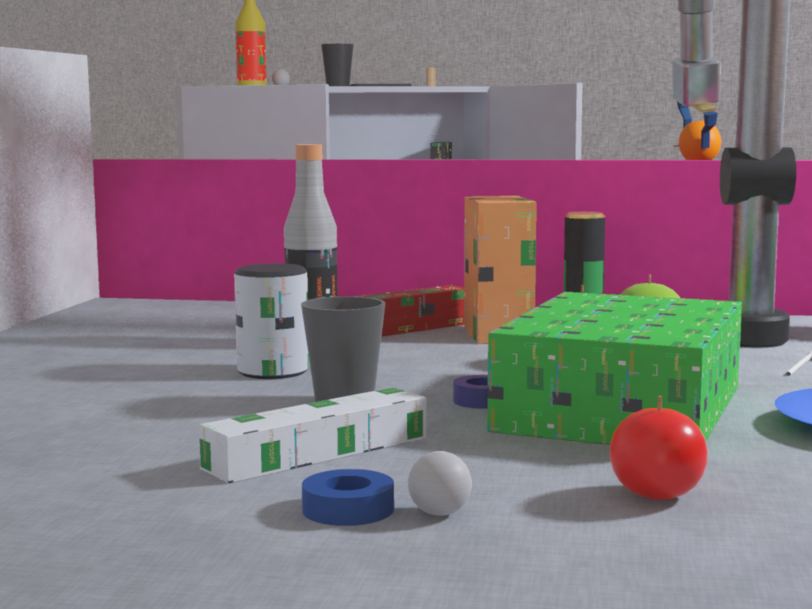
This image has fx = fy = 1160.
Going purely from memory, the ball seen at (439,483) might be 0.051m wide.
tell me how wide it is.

approx. 0.041m

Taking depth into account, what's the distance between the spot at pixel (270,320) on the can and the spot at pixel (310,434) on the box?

approx. 0.295m

